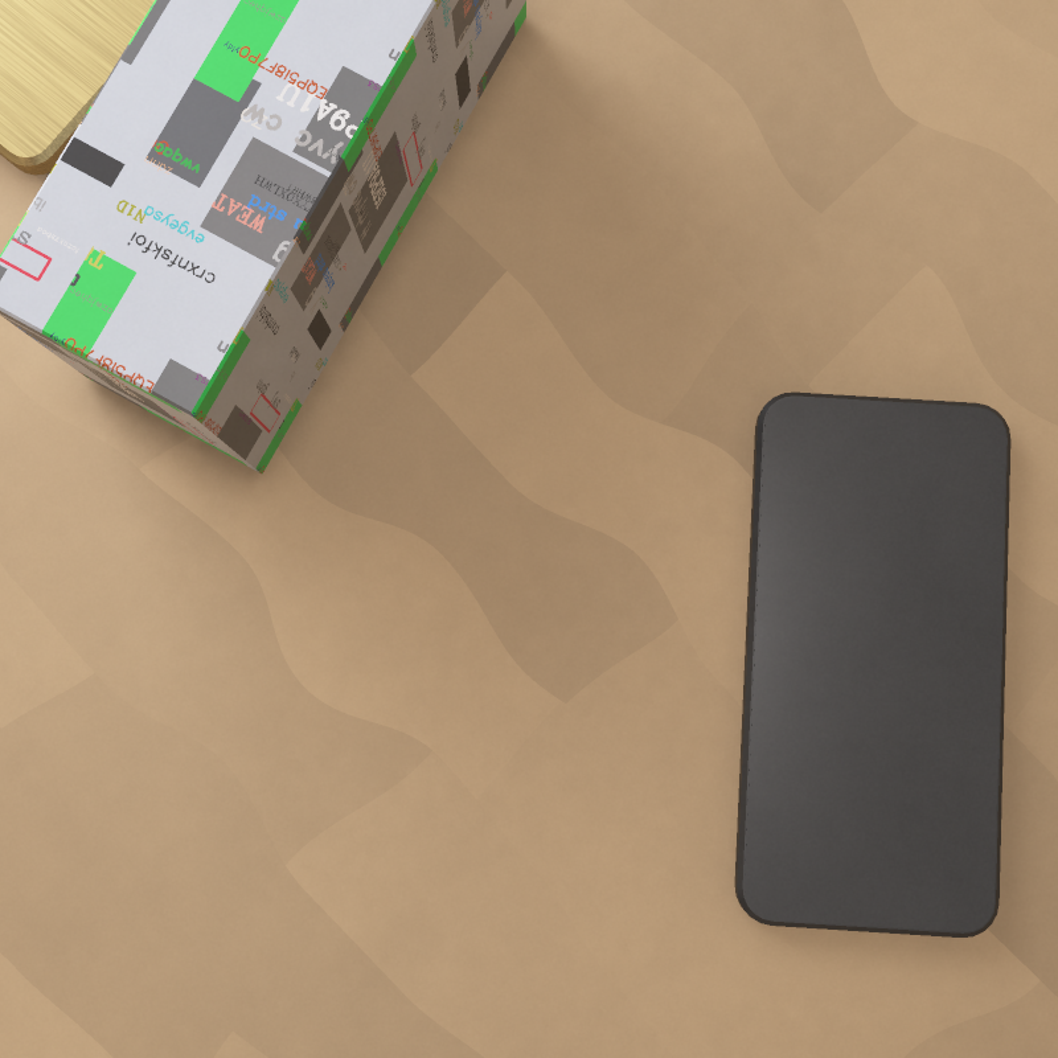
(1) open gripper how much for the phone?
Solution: 7.8 centimetres
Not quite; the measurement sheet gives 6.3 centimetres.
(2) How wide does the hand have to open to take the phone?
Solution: 6.3 centimetres
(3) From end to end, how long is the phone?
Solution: 12.9 centimetres
